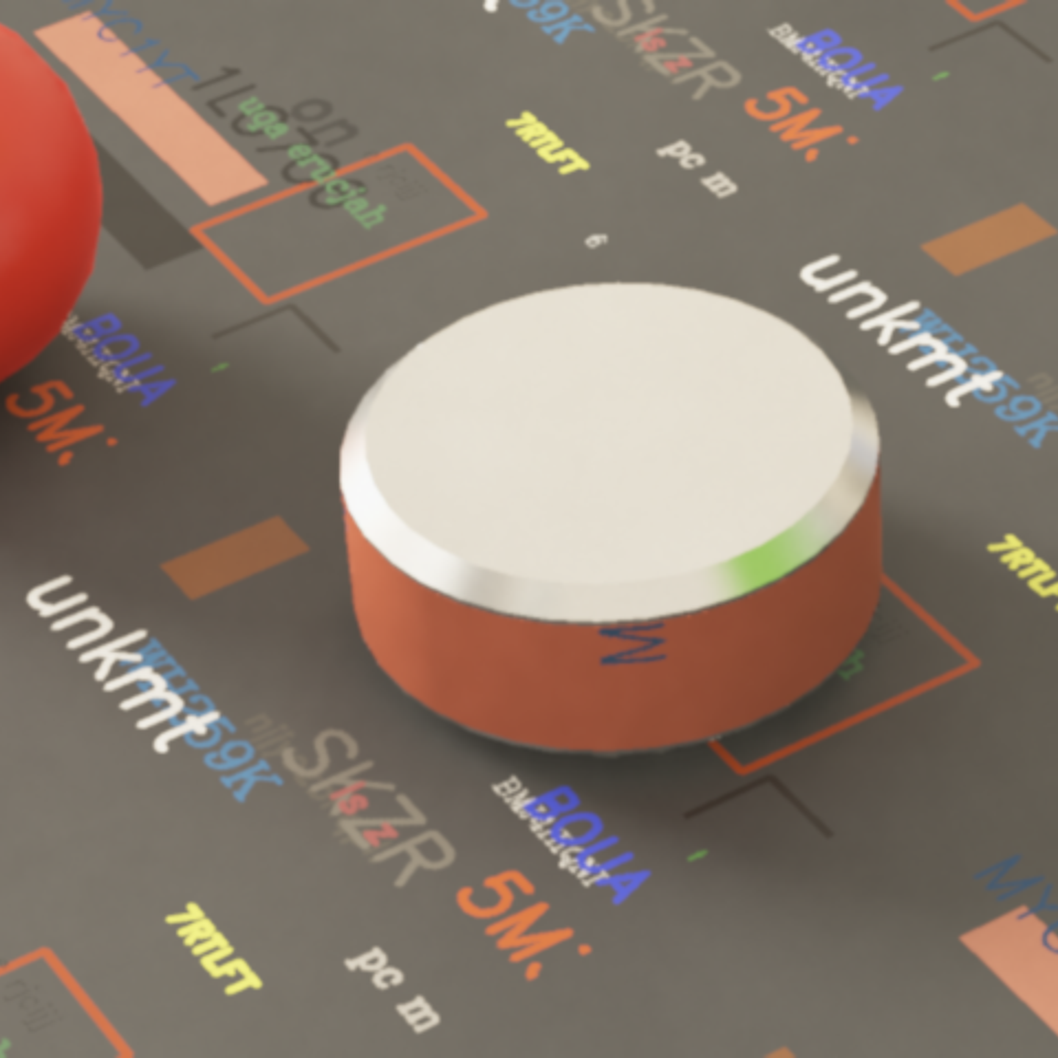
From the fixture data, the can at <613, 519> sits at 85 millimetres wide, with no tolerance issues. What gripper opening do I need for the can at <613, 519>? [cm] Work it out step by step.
True size = 8.5 cm (as stated)
Answer: 8.5 cm
